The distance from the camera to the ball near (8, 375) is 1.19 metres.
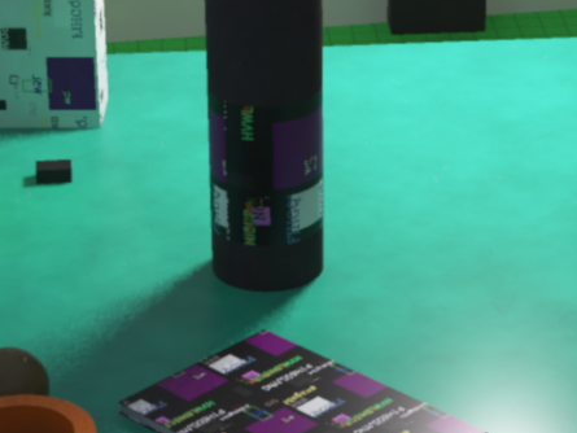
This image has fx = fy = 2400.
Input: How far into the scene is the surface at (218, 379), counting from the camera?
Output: Approx. 1.24 metres.
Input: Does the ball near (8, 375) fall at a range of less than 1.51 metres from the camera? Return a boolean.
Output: True
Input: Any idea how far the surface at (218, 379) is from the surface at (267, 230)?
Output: Approx. 0.12 metres.
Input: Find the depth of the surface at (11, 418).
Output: Approx. 1.17 metres.
